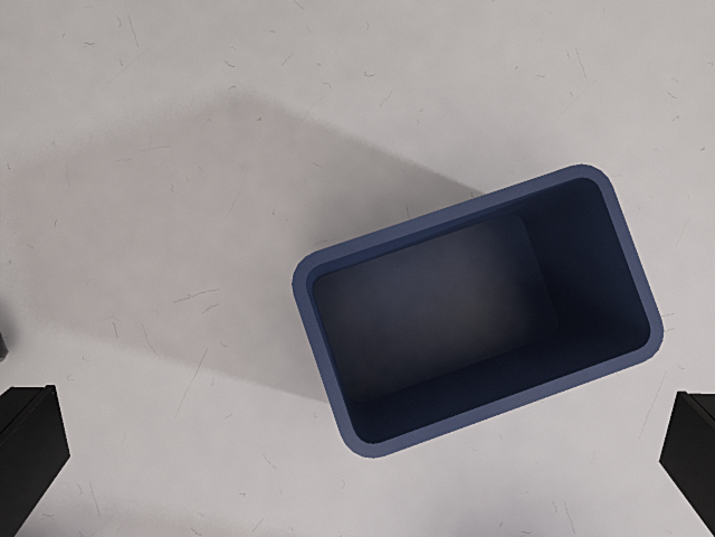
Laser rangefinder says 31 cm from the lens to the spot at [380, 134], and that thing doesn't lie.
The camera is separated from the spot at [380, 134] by 31 cm.
